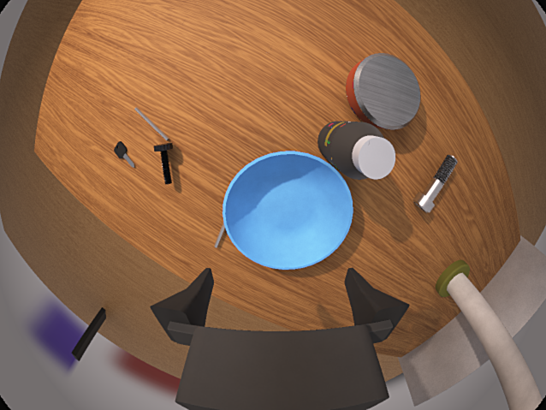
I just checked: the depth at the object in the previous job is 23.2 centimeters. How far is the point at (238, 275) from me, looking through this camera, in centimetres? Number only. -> 30.5
